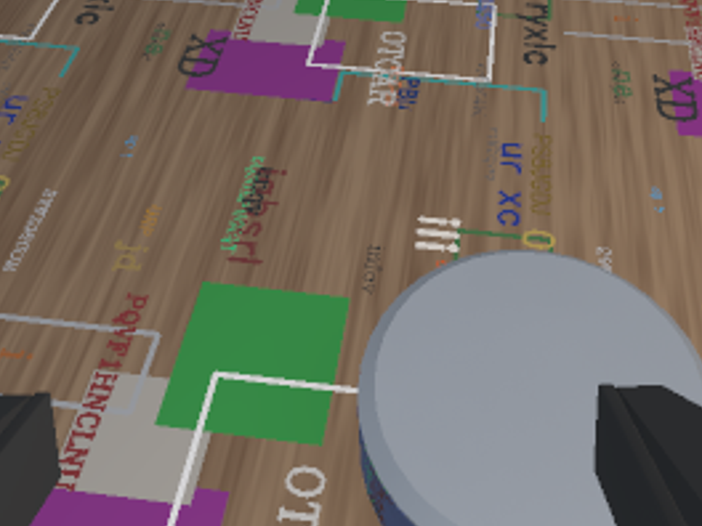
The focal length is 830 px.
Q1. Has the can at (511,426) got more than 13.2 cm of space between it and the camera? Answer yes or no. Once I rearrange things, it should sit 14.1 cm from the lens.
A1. yes

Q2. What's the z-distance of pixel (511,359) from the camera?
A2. 19.9 cm

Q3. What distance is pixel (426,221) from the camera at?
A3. 27 cm

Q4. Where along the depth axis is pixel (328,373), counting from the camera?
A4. 23.9 cm

